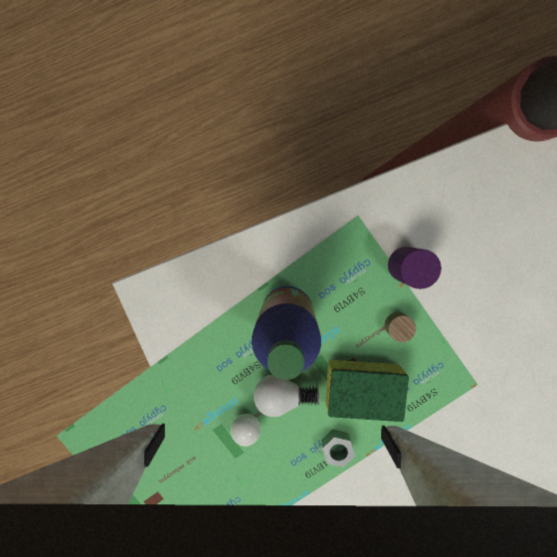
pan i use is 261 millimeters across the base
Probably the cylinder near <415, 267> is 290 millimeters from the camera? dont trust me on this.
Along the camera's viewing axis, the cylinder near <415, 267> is 419 millimeters out.
